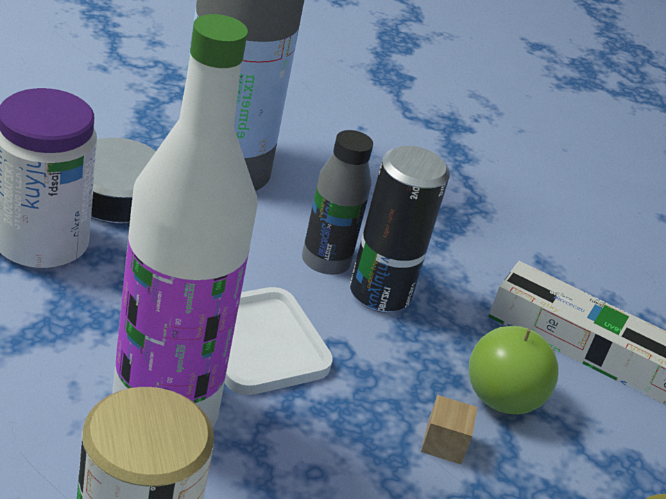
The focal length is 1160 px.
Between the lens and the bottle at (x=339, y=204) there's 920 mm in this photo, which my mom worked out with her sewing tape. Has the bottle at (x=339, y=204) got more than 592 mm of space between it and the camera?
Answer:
yes
